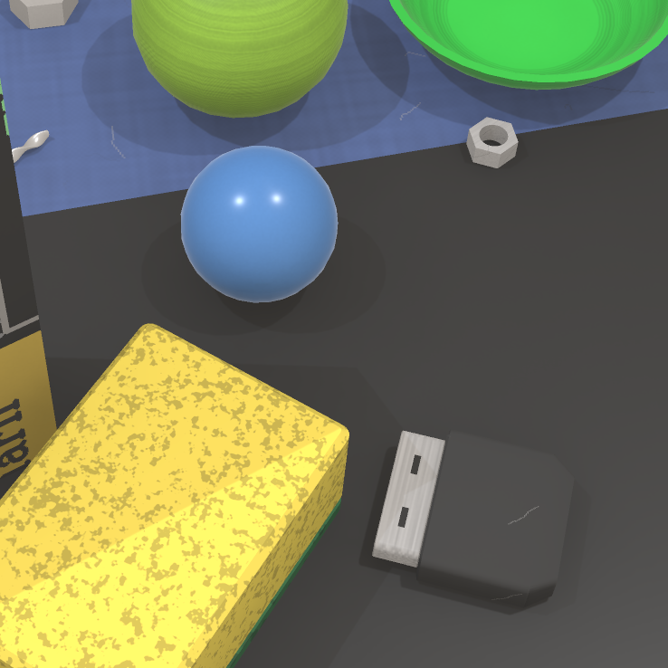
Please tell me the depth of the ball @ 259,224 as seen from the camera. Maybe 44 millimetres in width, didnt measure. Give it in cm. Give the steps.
Real span: about 4.1 cm
Edge pixels: (181, 224), (337, 224)
Span in pixels = 337 - 181 = 156 px
Focal length: about 1600 px
Distance = focal length * real span / span in pixels = 1600 * 4.1 / 156 = 42.1 cm
